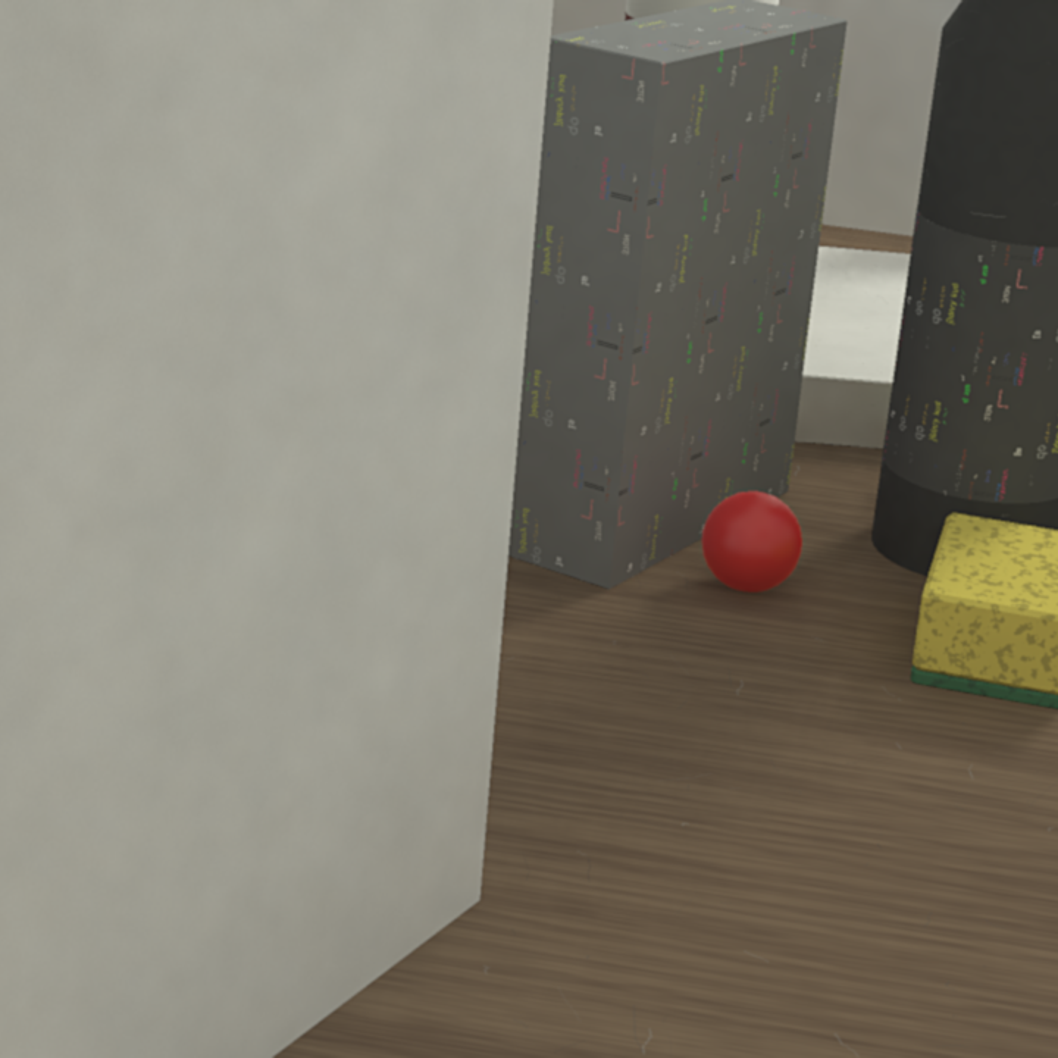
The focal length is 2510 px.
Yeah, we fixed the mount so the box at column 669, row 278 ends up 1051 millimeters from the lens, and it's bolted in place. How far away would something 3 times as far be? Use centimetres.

315.3cm

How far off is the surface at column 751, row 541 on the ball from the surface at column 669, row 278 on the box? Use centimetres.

11.7cm

